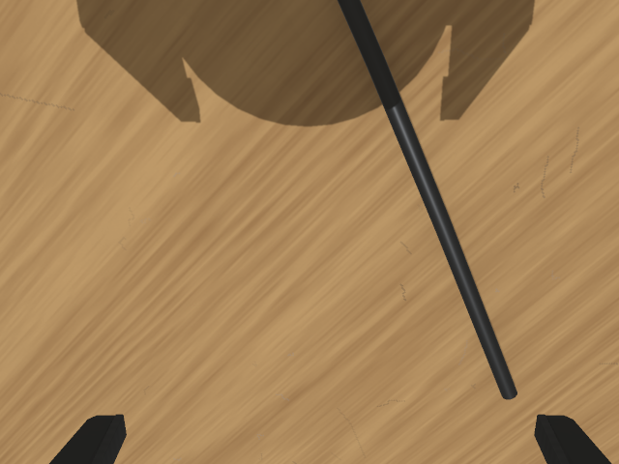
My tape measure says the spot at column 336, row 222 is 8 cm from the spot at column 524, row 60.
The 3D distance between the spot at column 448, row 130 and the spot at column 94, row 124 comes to 11 cm.
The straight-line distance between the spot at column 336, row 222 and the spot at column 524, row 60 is 8 cm.
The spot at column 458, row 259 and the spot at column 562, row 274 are 4 cm apart.
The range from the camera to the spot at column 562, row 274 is 22 cm.
